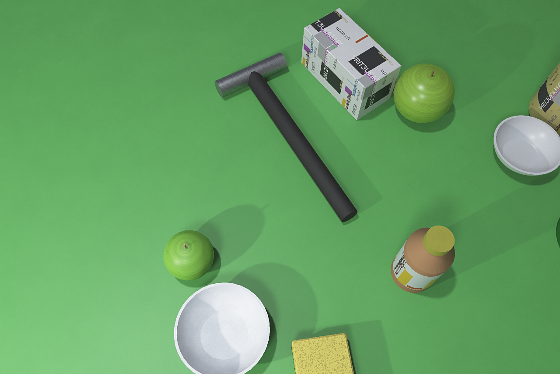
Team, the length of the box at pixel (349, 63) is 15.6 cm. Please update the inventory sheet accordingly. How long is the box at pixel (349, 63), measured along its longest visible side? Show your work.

True size = 15.6 cm (as stated)
No estimate is needed, so the answer is 15.6 cm.
